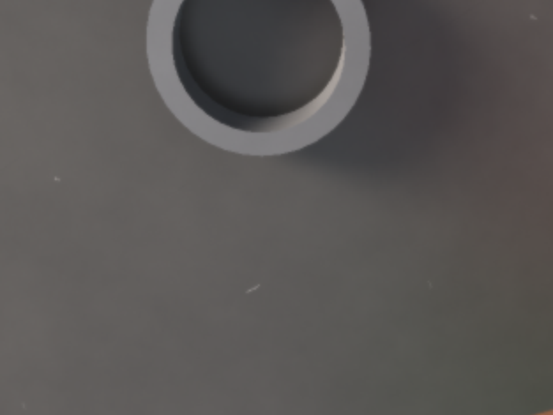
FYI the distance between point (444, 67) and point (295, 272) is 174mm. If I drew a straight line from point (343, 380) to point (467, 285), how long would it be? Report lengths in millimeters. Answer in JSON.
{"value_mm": 120}

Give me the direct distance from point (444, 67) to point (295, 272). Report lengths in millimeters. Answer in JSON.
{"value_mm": 174}

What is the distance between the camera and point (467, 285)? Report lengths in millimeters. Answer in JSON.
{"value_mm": 588}

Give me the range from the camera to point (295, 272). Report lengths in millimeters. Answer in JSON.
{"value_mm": 589}

